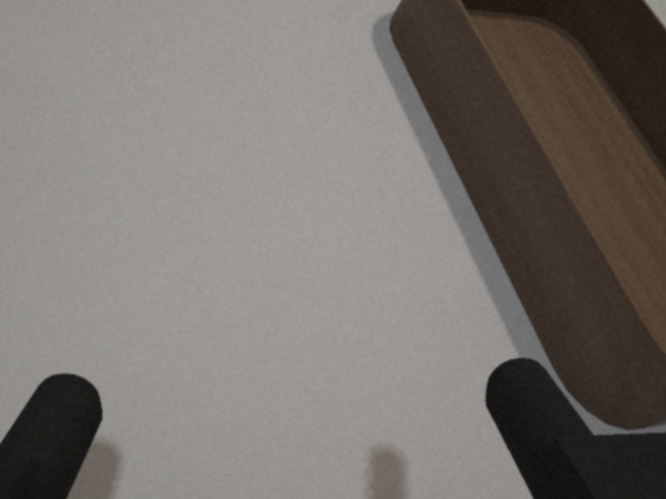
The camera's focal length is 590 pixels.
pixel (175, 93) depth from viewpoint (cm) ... 23.5
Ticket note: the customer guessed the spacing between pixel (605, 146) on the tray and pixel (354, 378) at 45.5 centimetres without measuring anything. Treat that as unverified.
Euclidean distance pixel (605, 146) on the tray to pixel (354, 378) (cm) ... 21.3
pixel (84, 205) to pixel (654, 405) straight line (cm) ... 21
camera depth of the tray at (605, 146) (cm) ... 32.8
